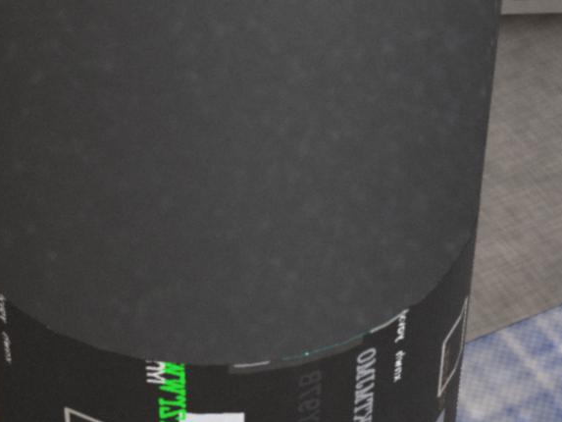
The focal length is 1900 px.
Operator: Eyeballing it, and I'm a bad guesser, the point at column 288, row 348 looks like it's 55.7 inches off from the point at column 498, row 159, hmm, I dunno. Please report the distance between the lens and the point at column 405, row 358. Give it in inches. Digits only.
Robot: 11.8
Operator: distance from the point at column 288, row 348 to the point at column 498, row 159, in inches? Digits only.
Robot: 50.1
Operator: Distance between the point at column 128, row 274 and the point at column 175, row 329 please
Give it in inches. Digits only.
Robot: 0.5
